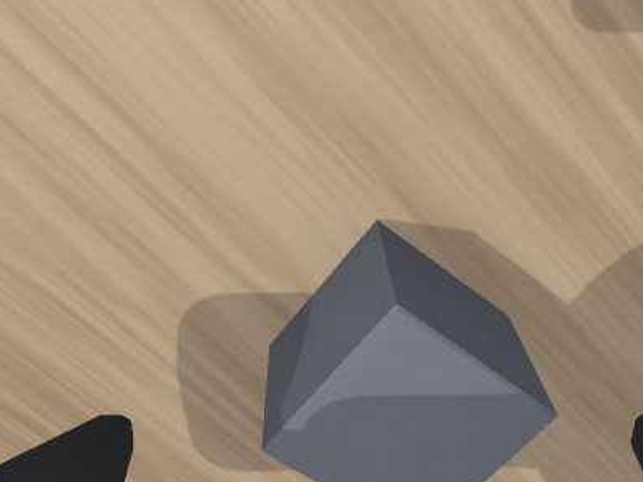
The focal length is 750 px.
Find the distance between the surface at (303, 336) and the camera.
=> 113 millimetres.
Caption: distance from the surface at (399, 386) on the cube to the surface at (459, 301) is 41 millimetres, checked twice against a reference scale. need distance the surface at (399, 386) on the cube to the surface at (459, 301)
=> 41 millimetres.
